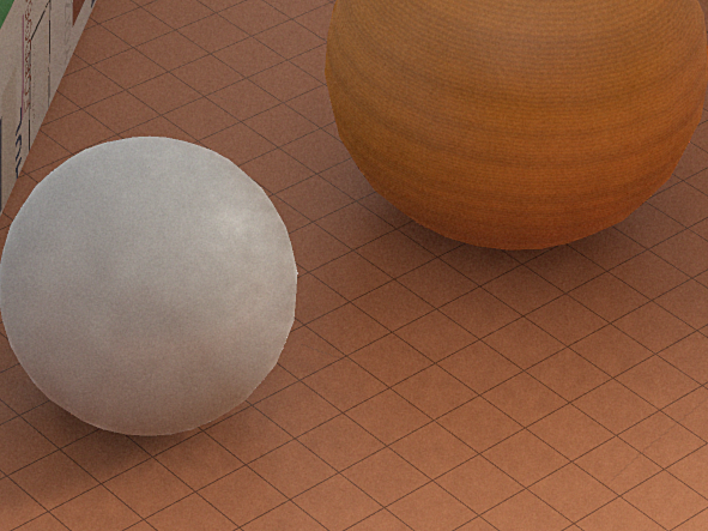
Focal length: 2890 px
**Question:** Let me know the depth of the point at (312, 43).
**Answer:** 0.508 m from the camera.

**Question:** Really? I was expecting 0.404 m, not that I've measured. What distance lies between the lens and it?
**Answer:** Roughly 0.508 m.

